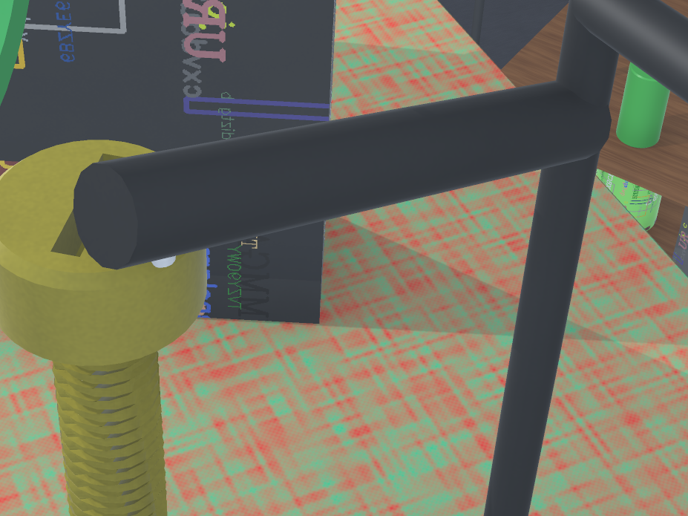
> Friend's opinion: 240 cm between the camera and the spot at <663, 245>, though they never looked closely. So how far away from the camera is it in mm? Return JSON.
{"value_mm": 1781}
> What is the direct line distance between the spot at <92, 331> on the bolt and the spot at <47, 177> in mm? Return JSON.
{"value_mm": 23}
